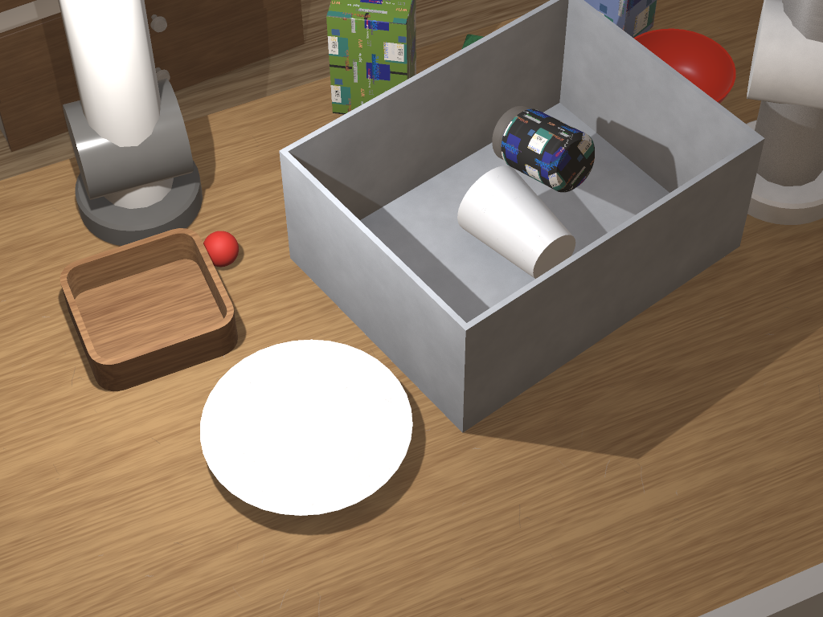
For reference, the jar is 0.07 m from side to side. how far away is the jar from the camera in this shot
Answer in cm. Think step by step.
Real size = 7.0 cm (your figure)
Opposite edges: (529, 176), (557, 120)
Size in pixels = sqrt((557 - 529)^2 + (176 - 120)^2) = 63 px
Focal length: about 1610 px
Depth = focal length * real size / size in pixels = 1610 * 7.0 / 63 = 178.9 cm
